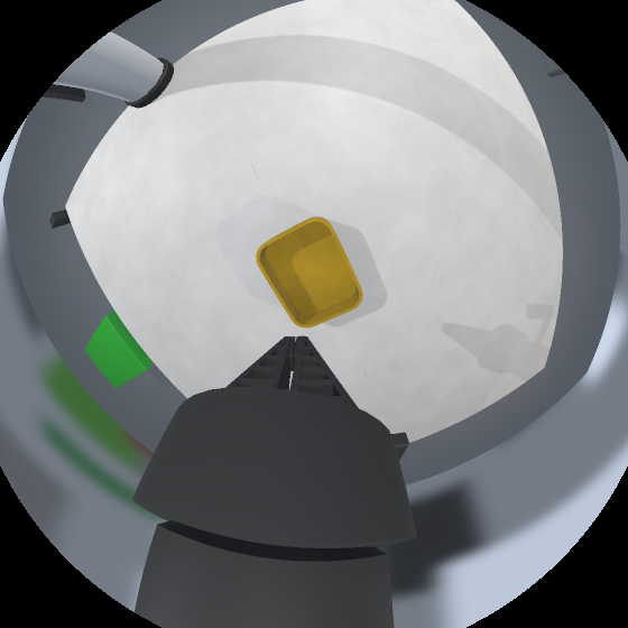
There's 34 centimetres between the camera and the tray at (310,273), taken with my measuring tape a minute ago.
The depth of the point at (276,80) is 19 centimetres.
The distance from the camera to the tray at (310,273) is 34 centimetres.
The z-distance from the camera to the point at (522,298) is 35 centimetres.
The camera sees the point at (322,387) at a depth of 11 centimetres.
